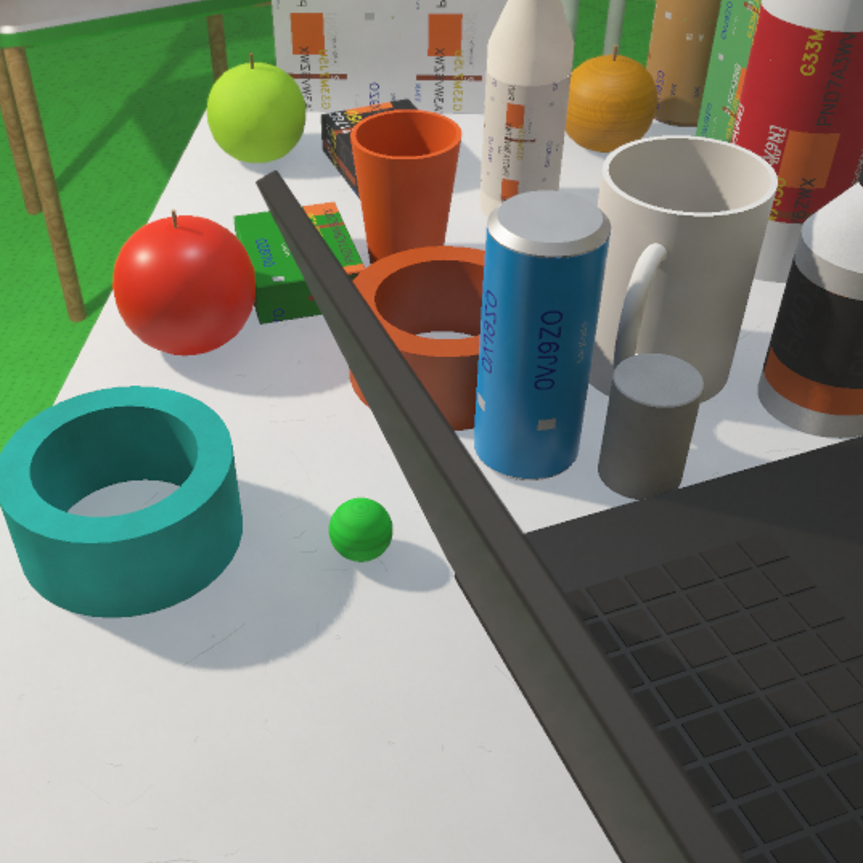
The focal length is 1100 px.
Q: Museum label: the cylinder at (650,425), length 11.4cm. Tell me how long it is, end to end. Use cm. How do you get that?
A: Real size ~ 11.4 cm, as given
No estimate is needed, so the answer is 11.4 cm.
